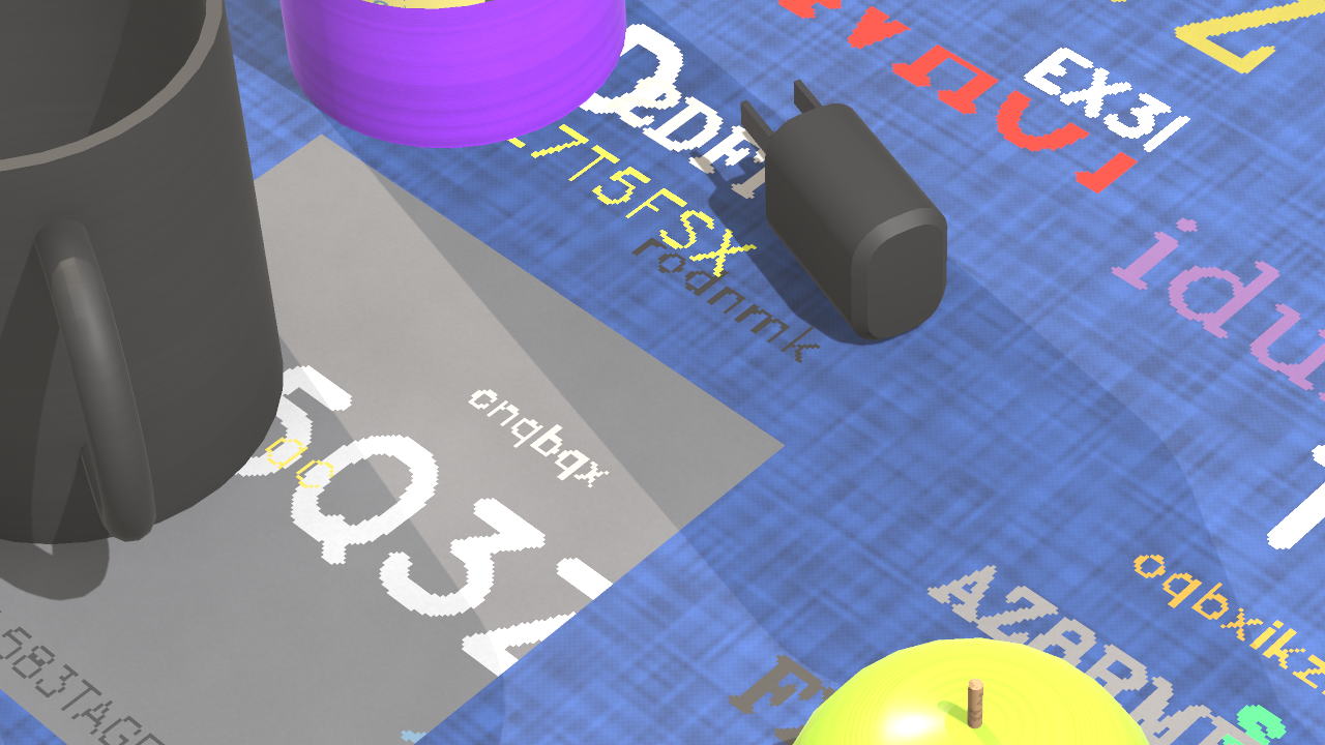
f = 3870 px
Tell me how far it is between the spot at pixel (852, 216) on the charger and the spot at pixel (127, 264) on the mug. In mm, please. 148
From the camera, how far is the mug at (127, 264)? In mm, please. 719
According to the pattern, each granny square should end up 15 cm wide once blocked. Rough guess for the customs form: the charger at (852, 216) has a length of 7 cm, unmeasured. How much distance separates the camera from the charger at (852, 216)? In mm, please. 774
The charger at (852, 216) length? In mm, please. 49
